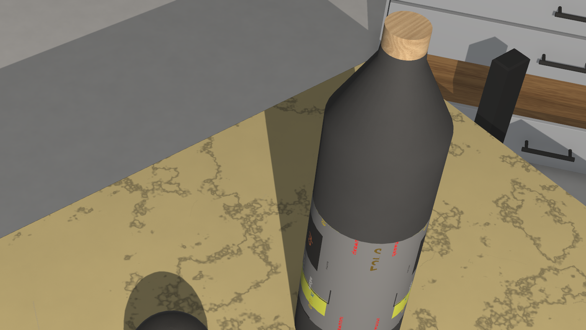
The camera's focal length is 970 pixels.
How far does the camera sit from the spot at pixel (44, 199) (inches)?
84
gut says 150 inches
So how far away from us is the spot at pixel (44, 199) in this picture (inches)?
84
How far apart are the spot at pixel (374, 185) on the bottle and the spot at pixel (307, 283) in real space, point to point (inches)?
5.7
